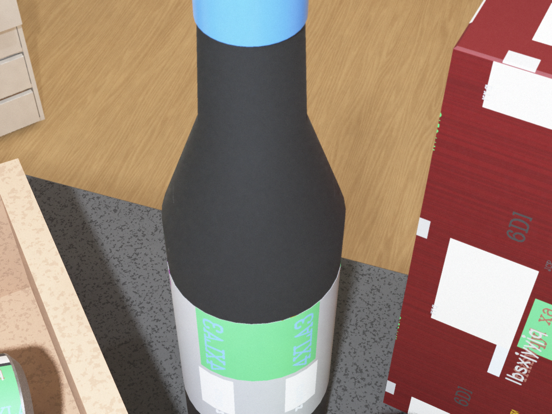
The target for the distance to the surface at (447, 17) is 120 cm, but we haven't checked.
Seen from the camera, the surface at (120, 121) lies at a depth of 189.4 cm.
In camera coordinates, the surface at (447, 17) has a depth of 216.4 cm.
